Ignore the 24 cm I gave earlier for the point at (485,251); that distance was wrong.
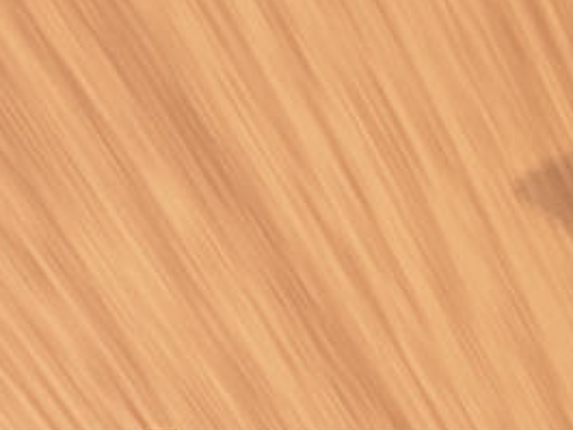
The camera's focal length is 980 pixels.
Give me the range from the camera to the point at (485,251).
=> 27.1 cm
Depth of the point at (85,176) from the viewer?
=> 28.3 cm
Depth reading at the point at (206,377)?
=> 30.1 cm
